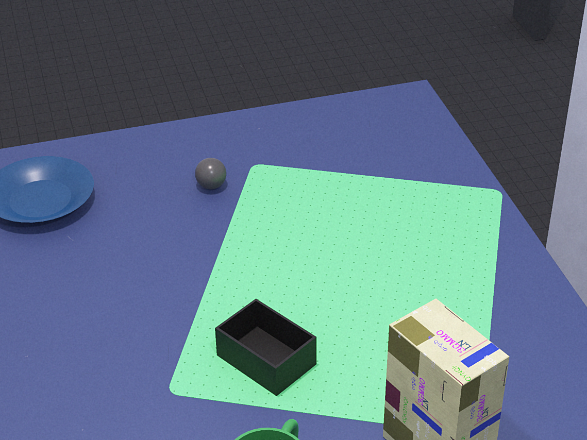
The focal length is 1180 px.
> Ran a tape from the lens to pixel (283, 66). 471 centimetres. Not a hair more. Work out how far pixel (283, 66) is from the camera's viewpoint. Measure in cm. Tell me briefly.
That's given as 471 centimetres.
